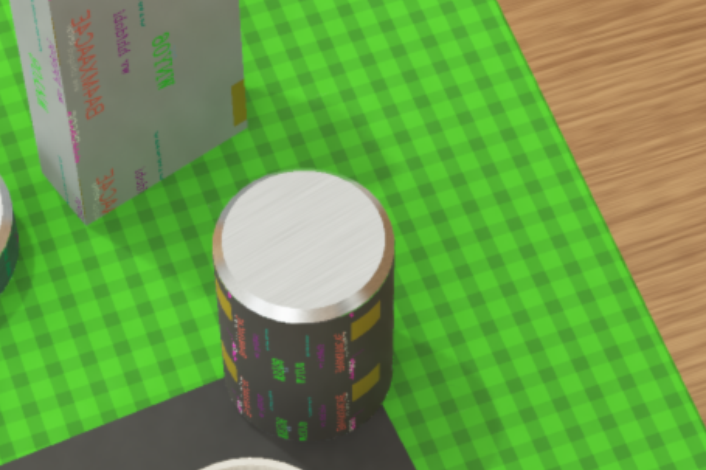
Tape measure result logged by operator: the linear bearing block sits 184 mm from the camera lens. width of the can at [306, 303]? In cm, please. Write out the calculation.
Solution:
Depth: about 111.9 cm
Endpoints: (218, 305), (393, 305)
Size in pixels = 393 - 218 = 175 px
Focal length: about 2740 px
Real size = depth * size in pixels / focal length = 111.9 * 175 / 2740 = 7.1 cm
